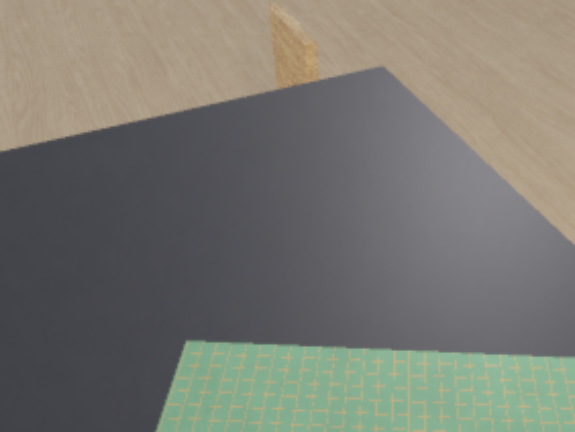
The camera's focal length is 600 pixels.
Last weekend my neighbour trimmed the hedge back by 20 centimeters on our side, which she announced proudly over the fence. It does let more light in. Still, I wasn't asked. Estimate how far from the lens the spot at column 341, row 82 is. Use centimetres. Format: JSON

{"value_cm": 60.6}

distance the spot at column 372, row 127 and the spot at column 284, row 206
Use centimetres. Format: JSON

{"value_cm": 13.1}

